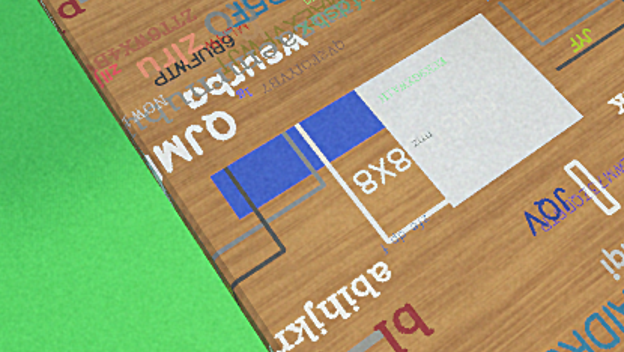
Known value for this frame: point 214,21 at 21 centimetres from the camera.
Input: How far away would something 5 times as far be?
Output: Going by the figure you gave, it's 105 centimetres.
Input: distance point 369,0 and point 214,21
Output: 5 centimetres
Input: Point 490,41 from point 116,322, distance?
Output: 68 centimetres
